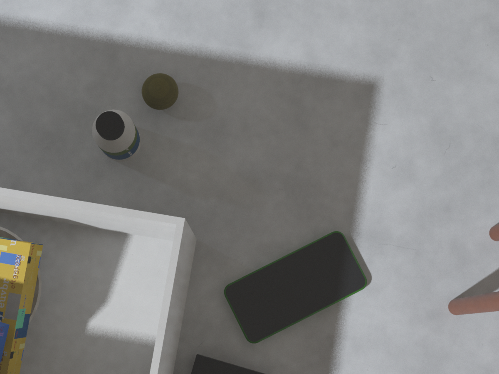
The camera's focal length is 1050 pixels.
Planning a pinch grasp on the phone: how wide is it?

It measures about 74 mm.

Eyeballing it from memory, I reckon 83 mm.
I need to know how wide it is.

Roughly 74 mm.

